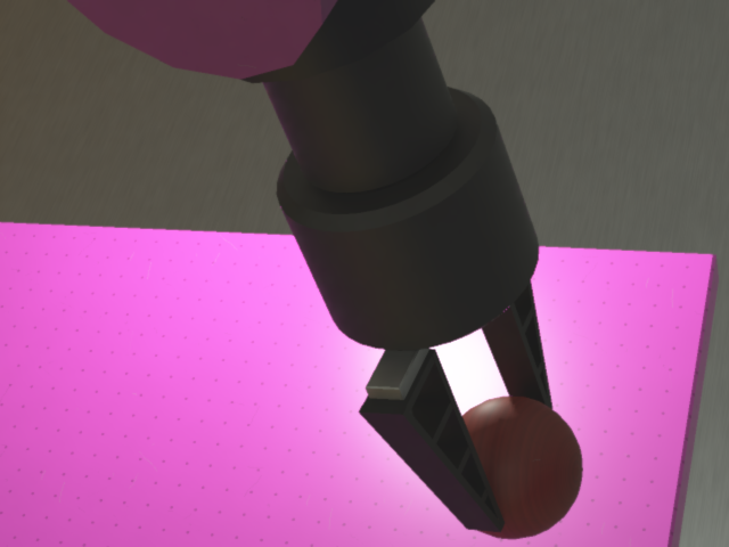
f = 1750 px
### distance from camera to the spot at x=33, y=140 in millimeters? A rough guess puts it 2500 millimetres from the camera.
2366 millimetres from the camera.

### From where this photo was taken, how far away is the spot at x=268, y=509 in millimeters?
1082 millimetres from the camera.

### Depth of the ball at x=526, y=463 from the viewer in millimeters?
Maybe 669 millimetres.

